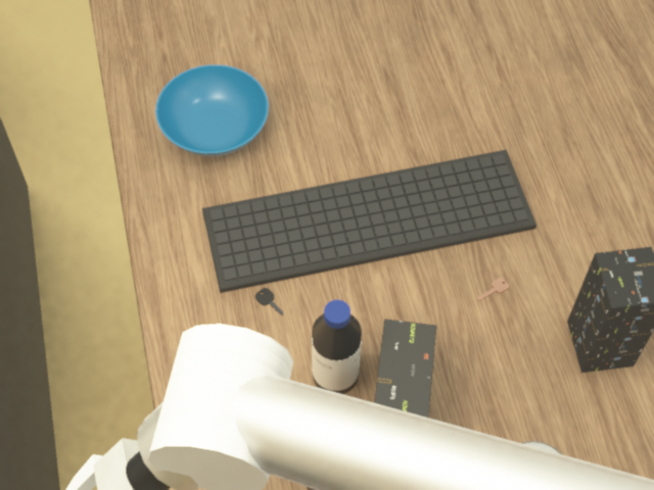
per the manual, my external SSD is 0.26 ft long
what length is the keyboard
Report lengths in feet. 1.4 ft
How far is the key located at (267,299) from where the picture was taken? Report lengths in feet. 4.7 ft
